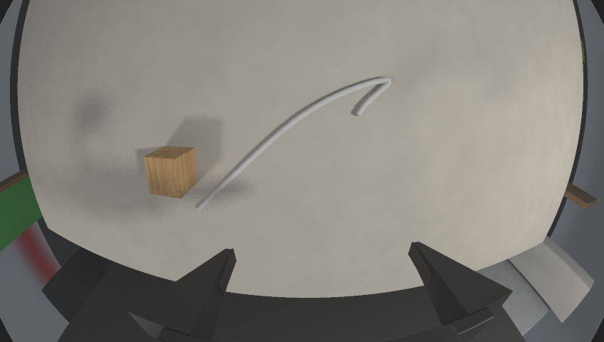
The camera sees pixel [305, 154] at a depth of 193 millimetres.
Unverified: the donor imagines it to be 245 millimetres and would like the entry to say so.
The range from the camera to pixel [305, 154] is 193 millimetres.
